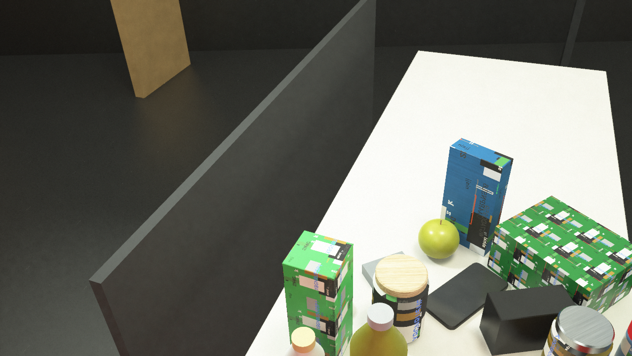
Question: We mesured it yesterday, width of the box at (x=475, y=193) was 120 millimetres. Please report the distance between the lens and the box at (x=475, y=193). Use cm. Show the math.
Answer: True size ≈ 12.0 cm (from the question)
Edge pixels: (444, 191), (502, 204)
Size in pixels = √((502 − 444)² + (204 − 191)²) = 59 px
Focal length ≈ 520 px
Distance from the camera = focal length × true size ÷ size in pixels = 520 × 12.0 ÷ 59 = 105.8 cm
